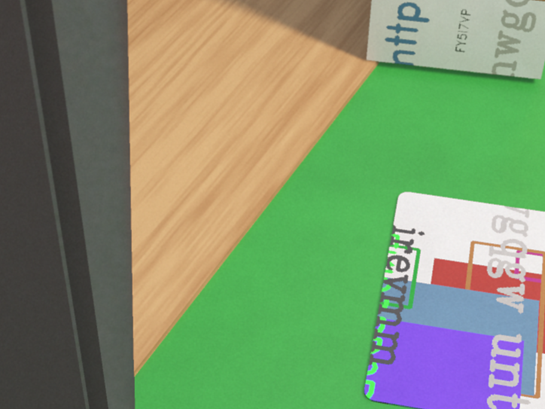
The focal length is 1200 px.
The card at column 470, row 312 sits 358 mm from the camera.
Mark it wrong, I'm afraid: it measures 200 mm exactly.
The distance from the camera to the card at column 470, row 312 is 200 mm.
